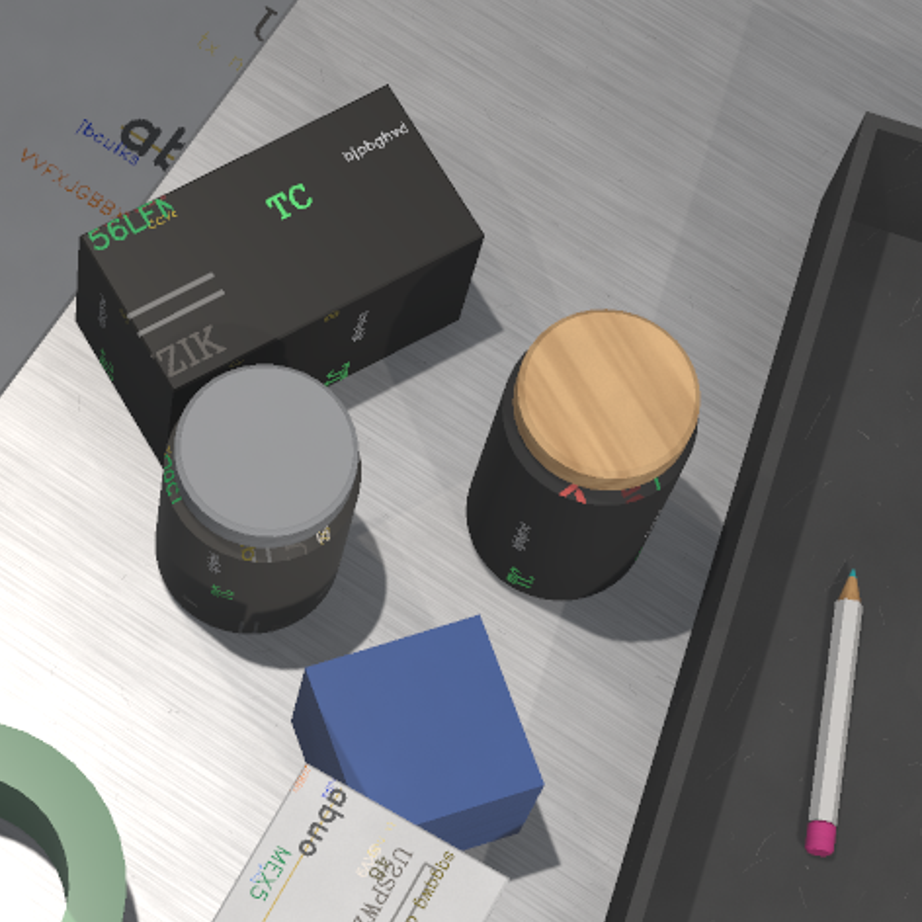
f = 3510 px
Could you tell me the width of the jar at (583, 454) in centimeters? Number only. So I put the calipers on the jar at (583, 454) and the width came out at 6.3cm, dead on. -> 6.3
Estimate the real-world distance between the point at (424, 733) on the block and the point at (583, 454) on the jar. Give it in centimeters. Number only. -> 10.9
